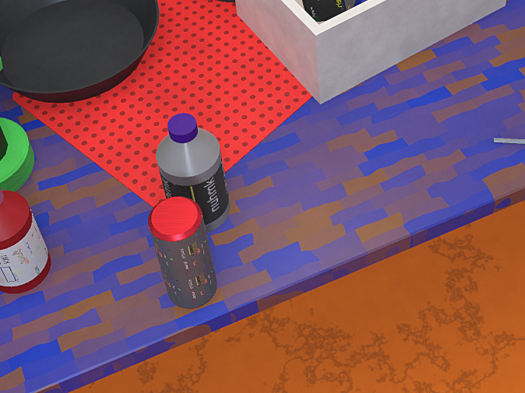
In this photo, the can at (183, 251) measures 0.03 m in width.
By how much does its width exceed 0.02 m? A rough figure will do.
0.01 m
